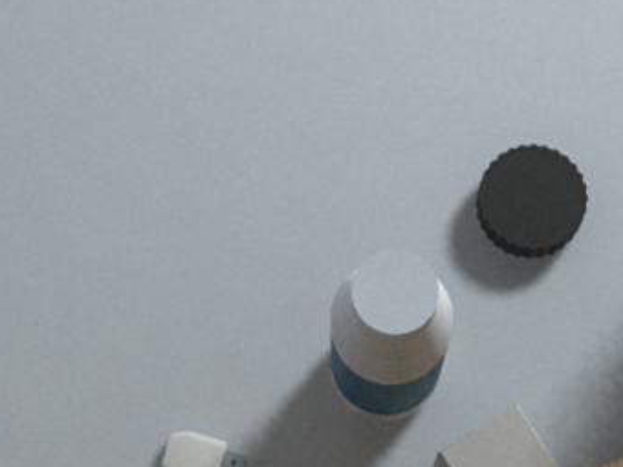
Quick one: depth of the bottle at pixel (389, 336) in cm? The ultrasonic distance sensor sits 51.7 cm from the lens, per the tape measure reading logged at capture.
65.3 cm
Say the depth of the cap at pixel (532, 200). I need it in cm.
78.2 cm
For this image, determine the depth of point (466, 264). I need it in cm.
79.1 cm
